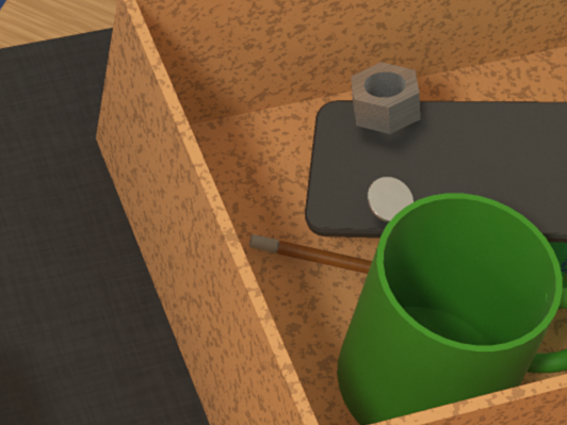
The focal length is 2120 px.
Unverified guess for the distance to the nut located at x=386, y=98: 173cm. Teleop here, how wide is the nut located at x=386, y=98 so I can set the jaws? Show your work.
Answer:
Distance ~ 104.3 cm
Edge pixels: (352, 101), (419, 94)
Span in pixels = sqrt((419 - 352)**2 + (101 - 94)**2) = 67 px
True span = distance * span in pixels / focal length = 104.3 * 67 / 2120 = 3.3 cm
